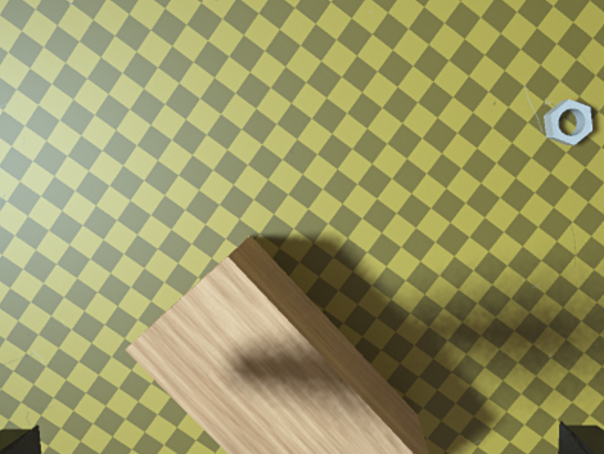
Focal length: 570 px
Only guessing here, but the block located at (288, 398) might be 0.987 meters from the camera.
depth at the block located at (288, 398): 0.163 meters.
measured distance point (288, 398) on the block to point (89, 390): 0.087 meters.
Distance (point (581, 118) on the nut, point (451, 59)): 0.047 meters.
